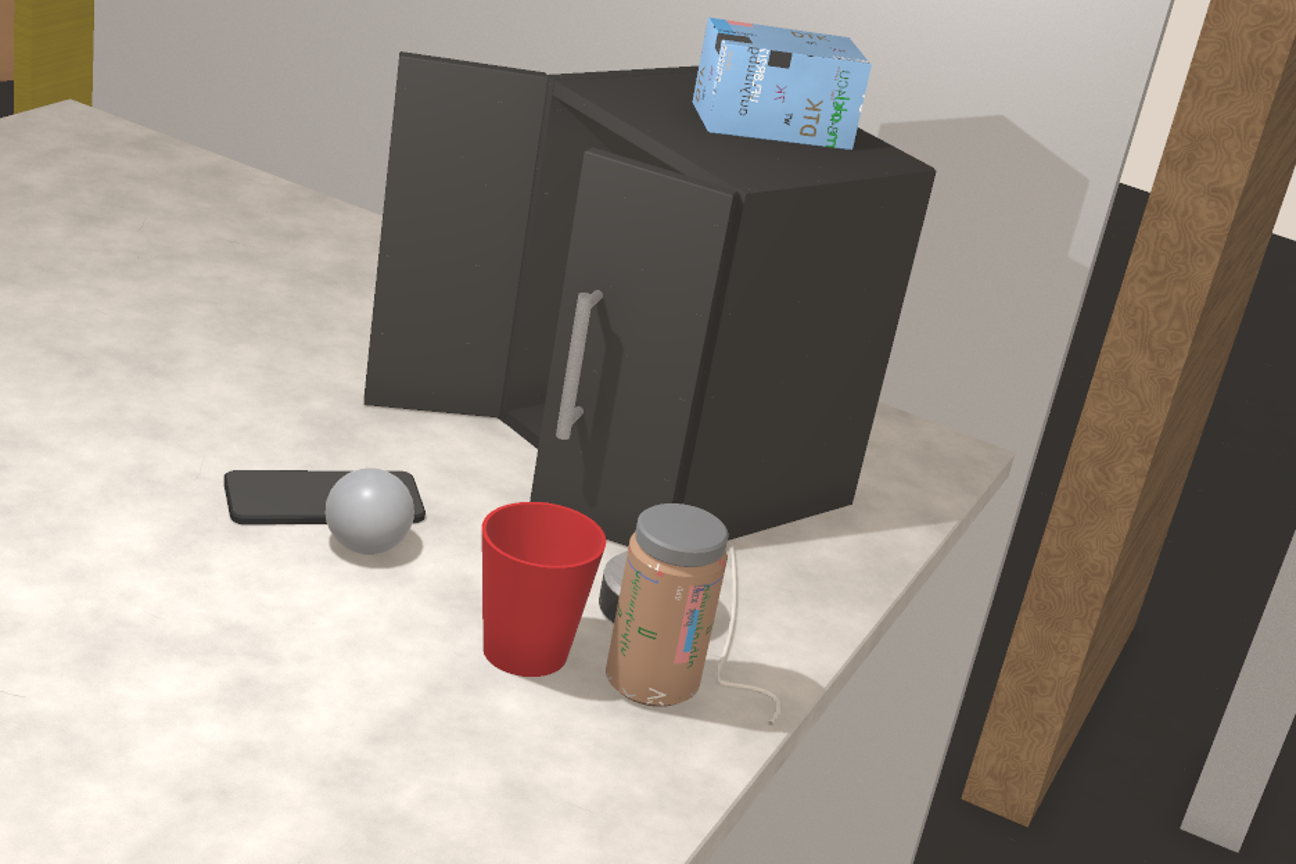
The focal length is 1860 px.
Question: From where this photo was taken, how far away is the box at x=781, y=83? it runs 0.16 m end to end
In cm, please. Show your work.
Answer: Physical size ≈ 16.0 cm (from the question)
Endpoints: (698, 73), (864, 97)
Size in pixels = √((864 − 698)² + (97 − 73)²) = 168 px
Depth = focal length × physical size / size in pixels = 1860 × 16.0 / 168 = 177.1 cm
